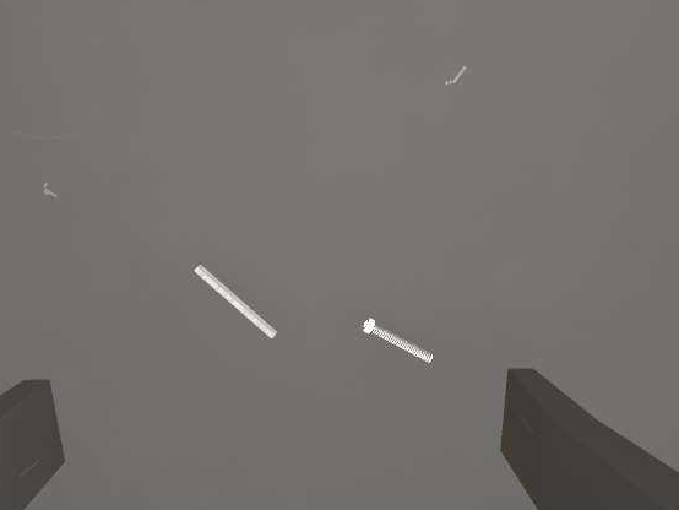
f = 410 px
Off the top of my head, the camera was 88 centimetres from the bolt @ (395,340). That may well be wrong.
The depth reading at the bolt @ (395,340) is 12.6 centimetres.
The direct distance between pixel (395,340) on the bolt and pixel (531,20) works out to 9.6 centimetres.
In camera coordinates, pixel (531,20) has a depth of 11.1 centimetres.
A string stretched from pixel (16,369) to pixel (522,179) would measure 16.5 centimetres.
